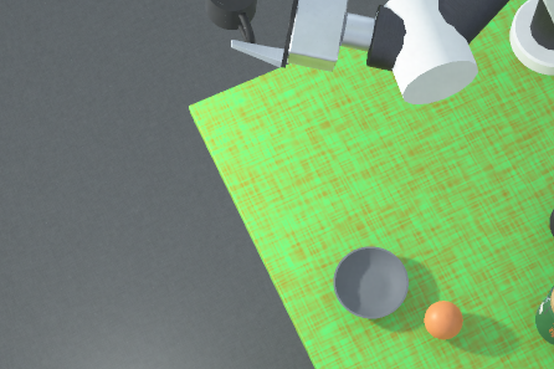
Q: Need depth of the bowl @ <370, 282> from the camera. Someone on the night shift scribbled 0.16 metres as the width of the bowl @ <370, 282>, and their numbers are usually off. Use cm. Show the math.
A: True span: about 11.2 cm
Edge pixels: (344, 256), (397, 309)
Span in pixels = sqrt((397 - 344)^2 + (309 - 256)^2) = 75 px
Focal length: about 1070 px
Depth = focal length * true span / span in pixels = 1070 * 11.2 / 75 = 159.8 cm
